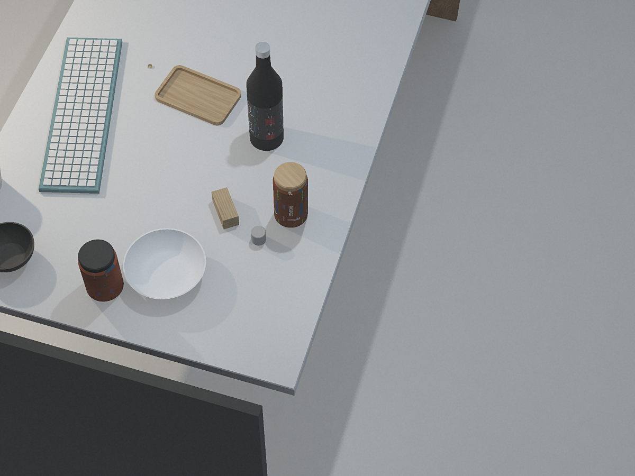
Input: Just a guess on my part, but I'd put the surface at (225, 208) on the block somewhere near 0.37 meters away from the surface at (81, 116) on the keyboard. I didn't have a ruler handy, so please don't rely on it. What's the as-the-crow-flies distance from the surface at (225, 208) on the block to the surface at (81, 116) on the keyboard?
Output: 0.42 meters
